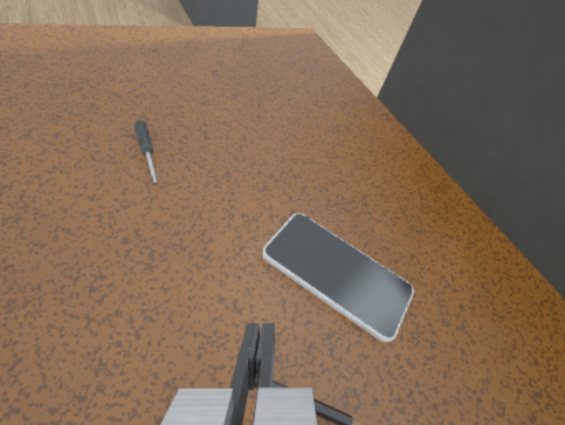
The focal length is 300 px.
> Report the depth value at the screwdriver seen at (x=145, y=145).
About 33 cm
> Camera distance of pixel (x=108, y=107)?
About 37.6 cm
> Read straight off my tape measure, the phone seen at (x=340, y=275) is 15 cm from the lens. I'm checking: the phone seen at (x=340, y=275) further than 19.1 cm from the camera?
No
